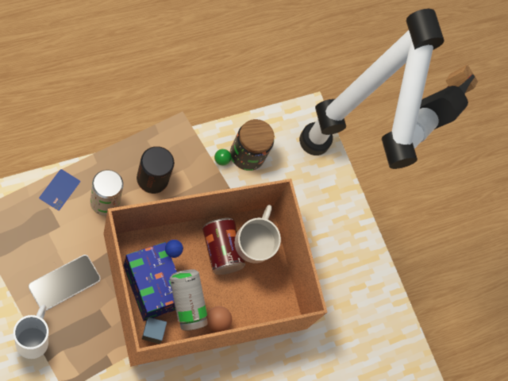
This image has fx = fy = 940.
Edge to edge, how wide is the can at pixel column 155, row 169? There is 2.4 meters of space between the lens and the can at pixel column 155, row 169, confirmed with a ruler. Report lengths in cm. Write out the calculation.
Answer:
Distance from the camera ≈ 240.0 cm (as stated)
Endpoints: (138, 165), (171, 174)
Span in the image = √((171 − 138)² + (174 − 165)²) = 34 px
Physical span = distance from the camera × span in the image ÷ focal length = 240.0 × 34 ÷ 940 = 8.7 cm
